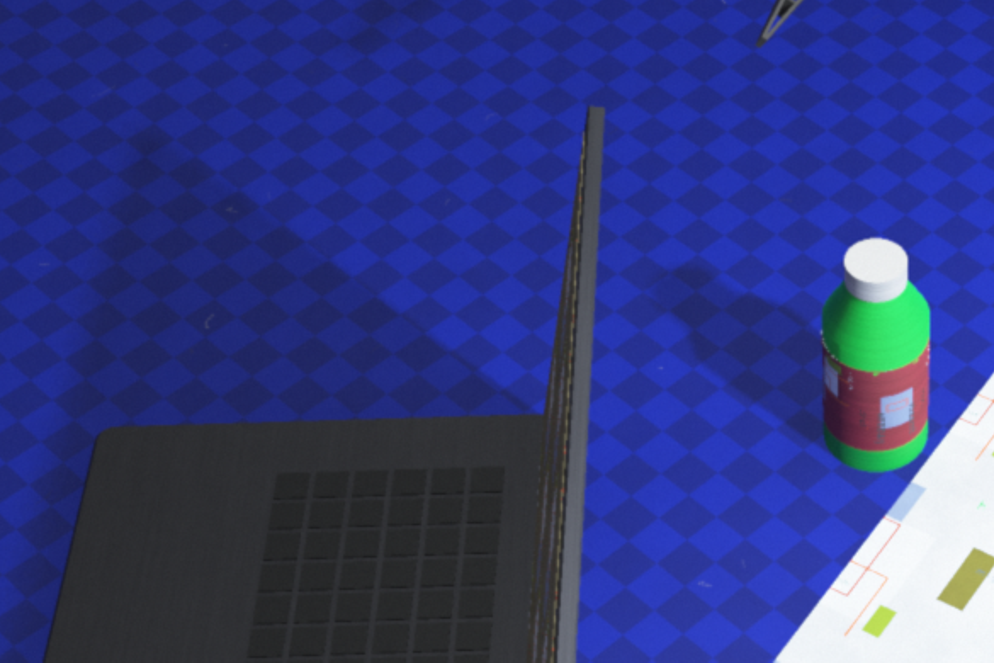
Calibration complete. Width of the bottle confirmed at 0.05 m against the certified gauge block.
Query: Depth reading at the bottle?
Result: The camera is 1.32 m from the bottle.
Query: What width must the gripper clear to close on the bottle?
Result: 0.05 m
